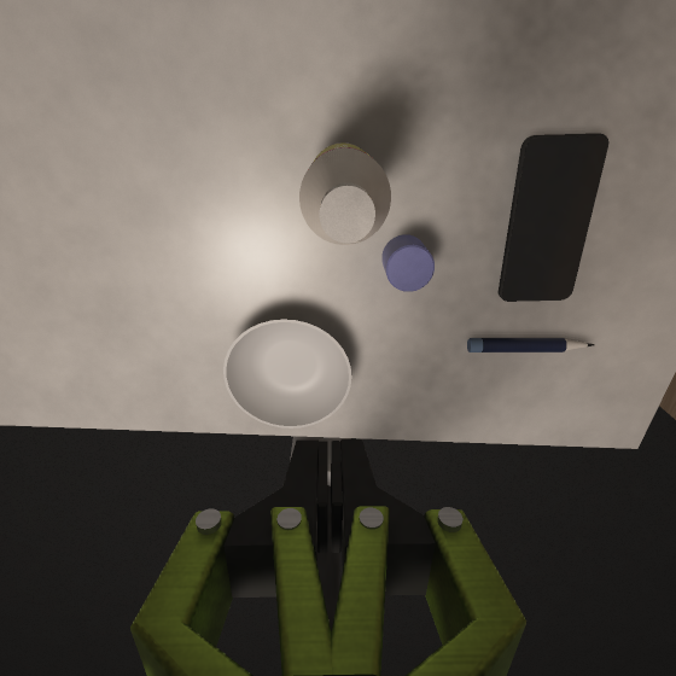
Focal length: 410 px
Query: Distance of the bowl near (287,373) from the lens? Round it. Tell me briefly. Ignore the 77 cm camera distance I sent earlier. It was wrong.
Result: 47 cm, roughly.
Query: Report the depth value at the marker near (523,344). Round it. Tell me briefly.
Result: I'd say 44 cm.
